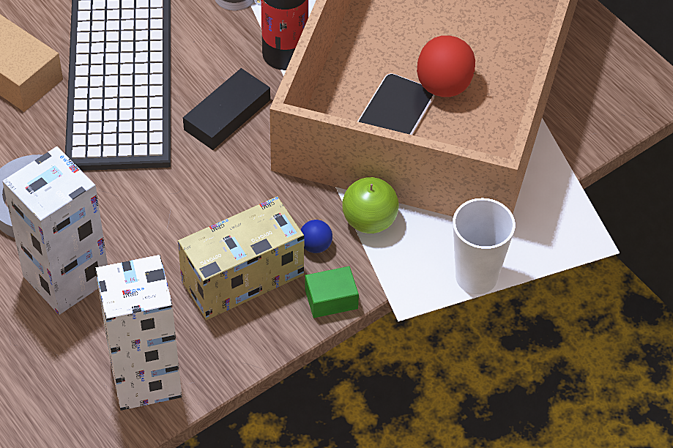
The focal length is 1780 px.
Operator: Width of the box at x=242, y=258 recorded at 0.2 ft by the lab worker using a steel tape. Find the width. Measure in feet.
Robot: 0.2
